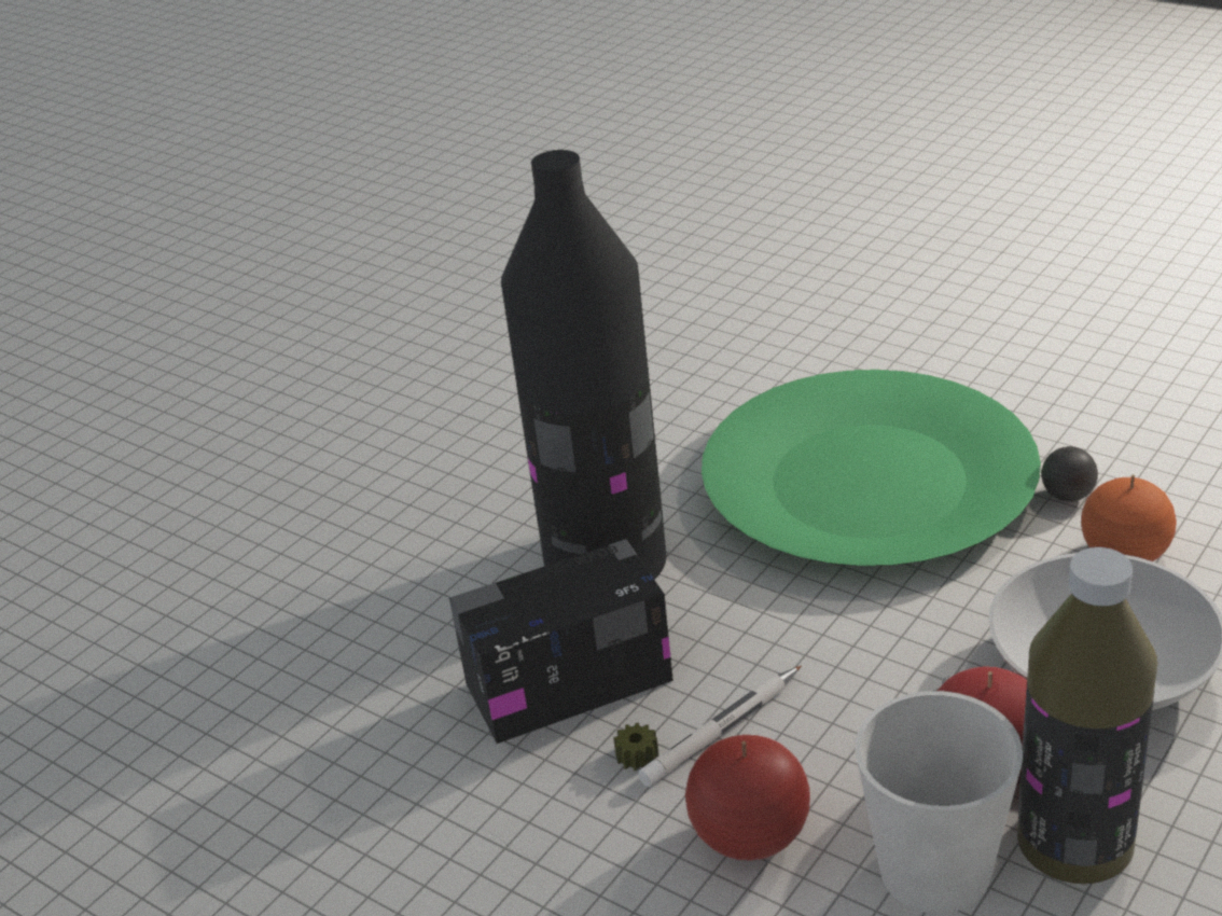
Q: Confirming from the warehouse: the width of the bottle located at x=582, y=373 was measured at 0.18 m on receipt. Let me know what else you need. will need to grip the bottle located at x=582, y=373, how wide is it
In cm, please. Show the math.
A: True size ≈ 18.0 cm (as stated)
There's nothing to calculate: the width is 18.0 cm.
